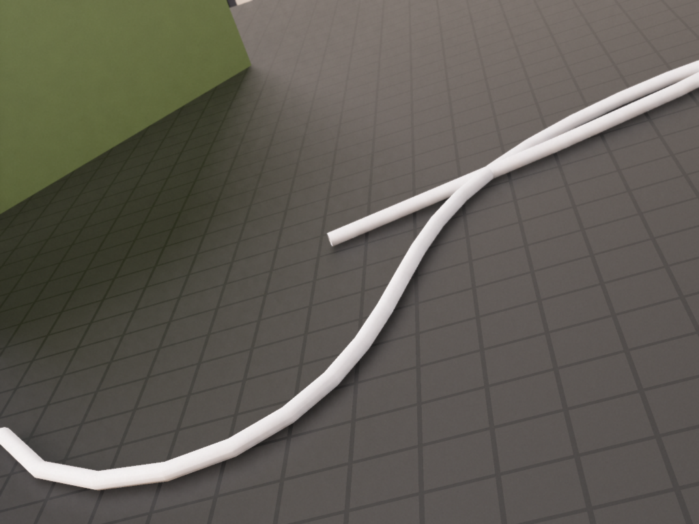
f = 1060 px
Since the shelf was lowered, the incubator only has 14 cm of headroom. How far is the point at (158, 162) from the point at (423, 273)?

roughly 18 cm

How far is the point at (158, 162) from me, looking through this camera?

That's 40 cm.

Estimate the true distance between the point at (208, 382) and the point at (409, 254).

About 6 cm.

